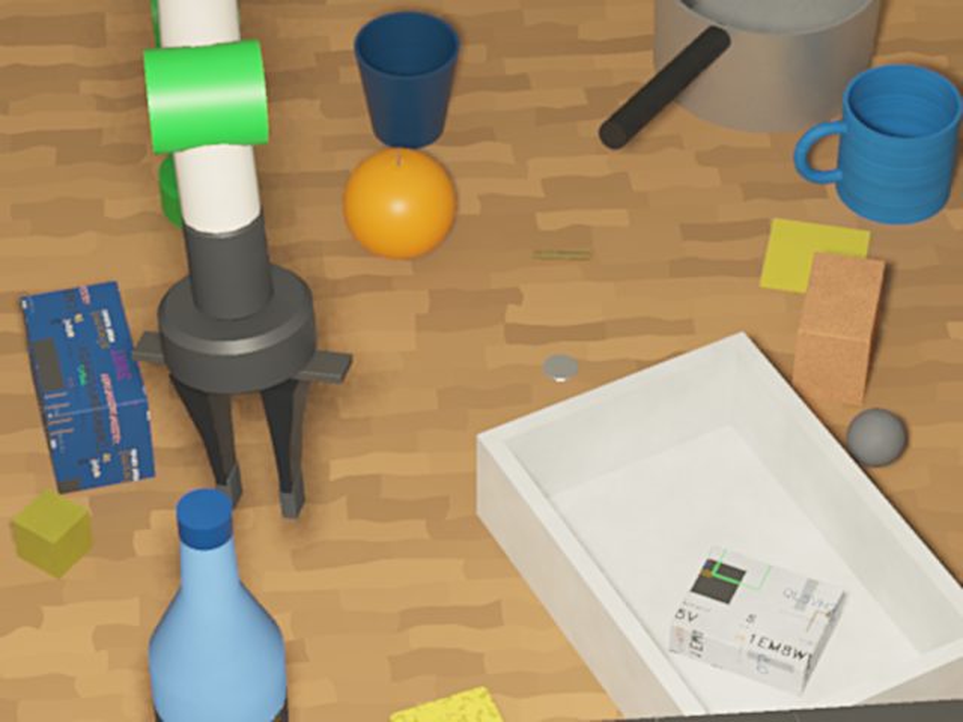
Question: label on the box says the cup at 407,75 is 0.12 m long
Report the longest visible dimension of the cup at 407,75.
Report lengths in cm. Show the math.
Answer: Actual size ≈ 12.0 cm (as stated)
So the length is 12.0 cm.
